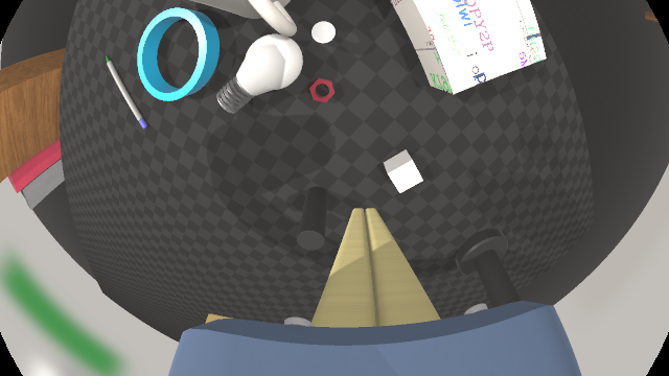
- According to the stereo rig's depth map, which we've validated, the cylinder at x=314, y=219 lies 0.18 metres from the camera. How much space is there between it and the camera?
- 0.18 metres
